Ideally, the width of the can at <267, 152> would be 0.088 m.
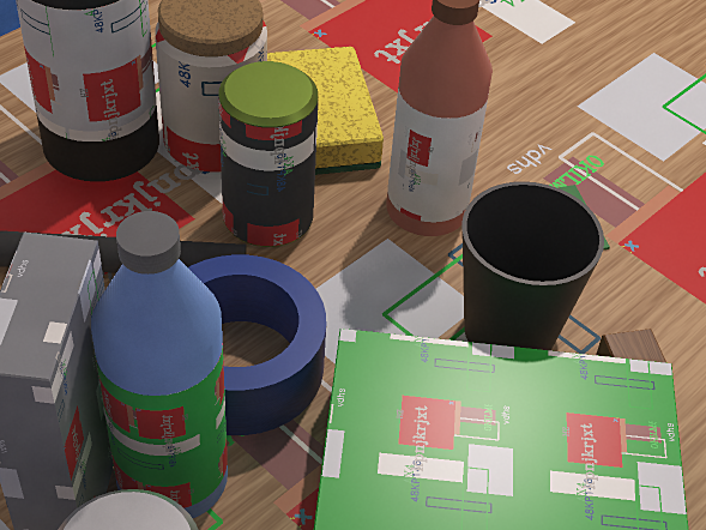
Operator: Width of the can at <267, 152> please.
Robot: 0.064 m
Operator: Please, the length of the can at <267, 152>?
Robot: 0.132 m
